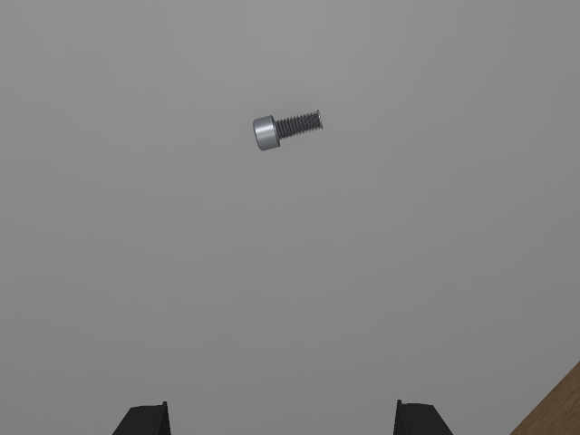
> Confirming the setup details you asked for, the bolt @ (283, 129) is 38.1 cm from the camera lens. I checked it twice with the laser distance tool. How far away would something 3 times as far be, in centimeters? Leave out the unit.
114.3
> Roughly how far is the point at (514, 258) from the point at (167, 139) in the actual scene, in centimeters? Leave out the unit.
30.5
